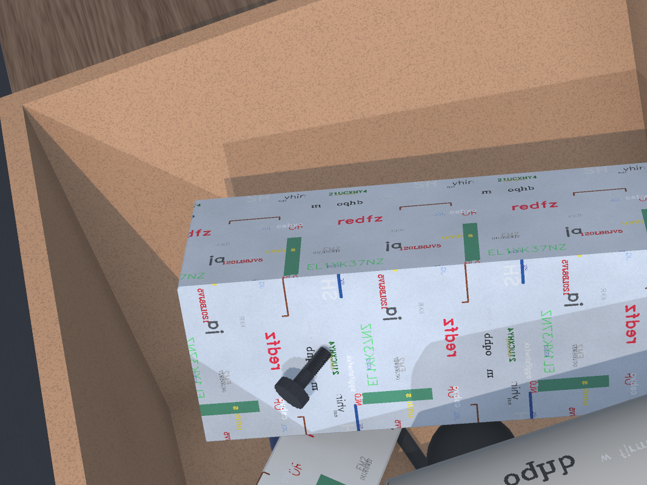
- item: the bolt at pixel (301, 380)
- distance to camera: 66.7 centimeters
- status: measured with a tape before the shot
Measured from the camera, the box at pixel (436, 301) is 66.3 centimeters away.
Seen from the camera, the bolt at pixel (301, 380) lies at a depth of 66.7 centimeters.
